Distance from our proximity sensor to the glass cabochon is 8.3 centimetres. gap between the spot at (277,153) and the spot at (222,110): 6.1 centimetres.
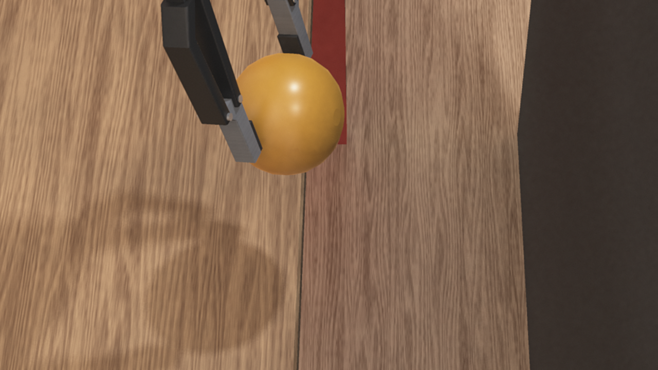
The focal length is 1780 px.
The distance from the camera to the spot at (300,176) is 115.1 centimetres.
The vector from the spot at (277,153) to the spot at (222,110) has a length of 6.1 centimetres.
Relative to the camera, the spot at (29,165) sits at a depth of 116 centimetres.
